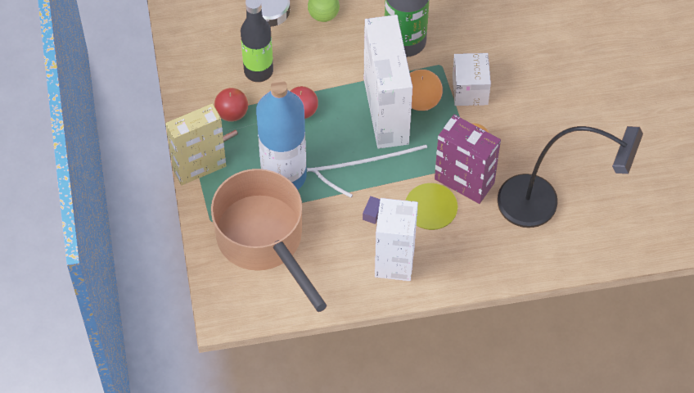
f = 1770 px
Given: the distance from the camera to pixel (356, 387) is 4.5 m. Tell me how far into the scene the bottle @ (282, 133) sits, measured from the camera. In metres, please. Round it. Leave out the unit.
3.7

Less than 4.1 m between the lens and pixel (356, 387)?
No.

